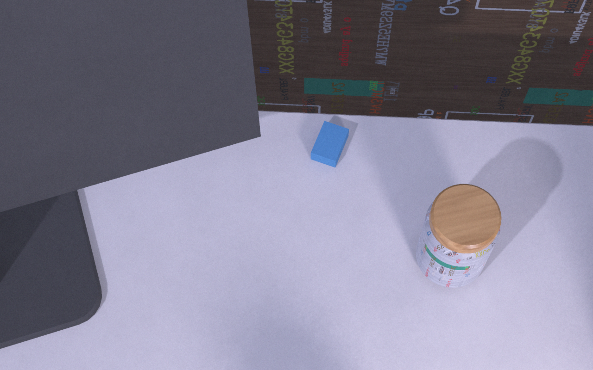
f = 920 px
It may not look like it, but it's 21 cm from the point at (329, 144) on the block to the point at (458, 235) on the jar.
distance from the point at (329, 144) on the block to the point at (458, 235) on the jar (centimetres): 21
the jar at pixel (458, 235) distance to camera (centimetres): 85
